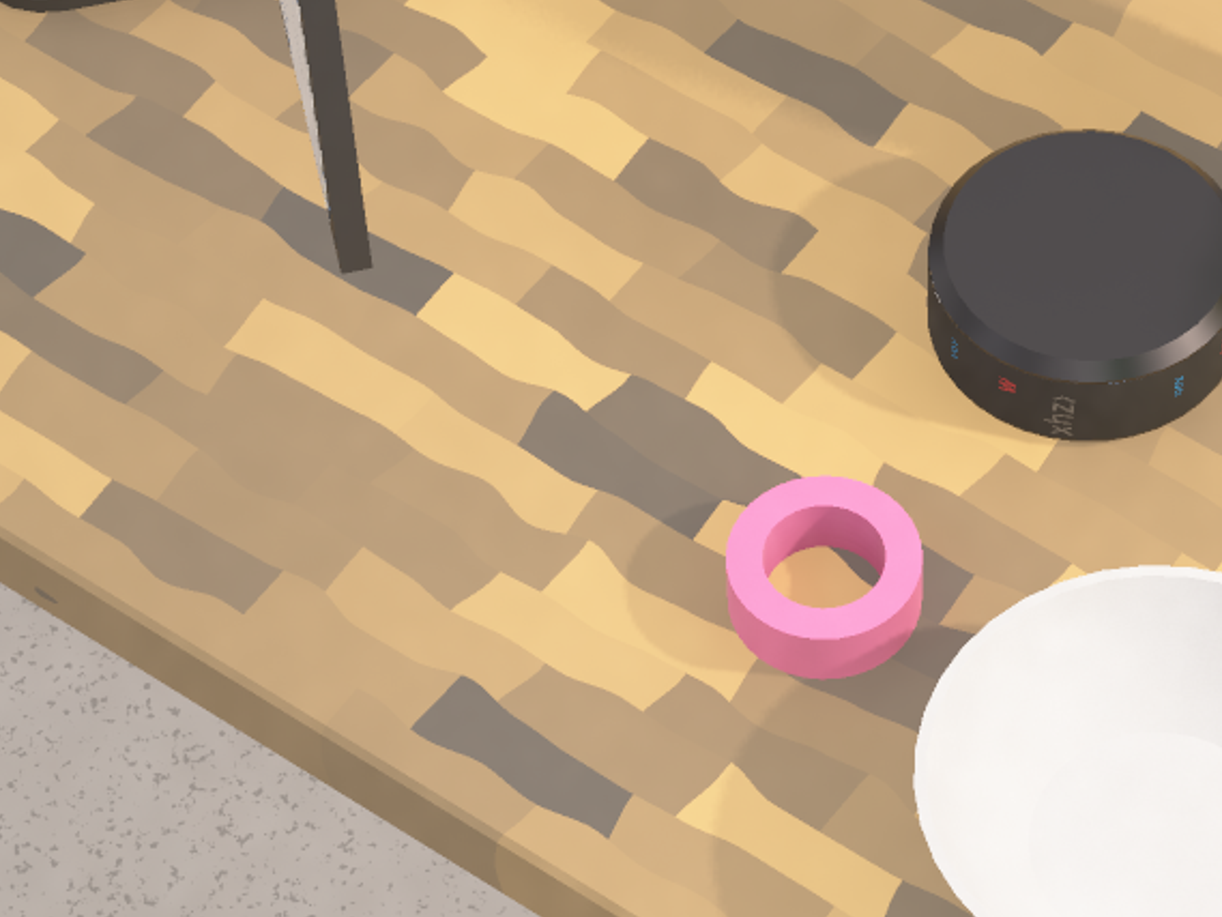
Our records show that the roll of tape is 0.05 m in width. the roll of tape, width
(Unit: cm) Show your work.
Physical size = 5.0 cm (your figure)
No estimate is needed, so the answer is 5.0 cm.
